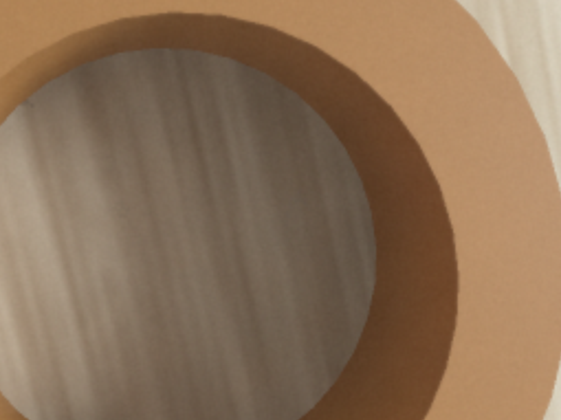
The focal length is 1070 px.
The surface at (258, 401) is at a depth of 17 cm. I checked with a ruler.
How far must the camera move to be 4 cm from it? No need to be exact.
13 cm.
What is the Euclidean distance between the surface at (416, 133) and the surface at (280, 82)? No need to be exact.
4 cm.
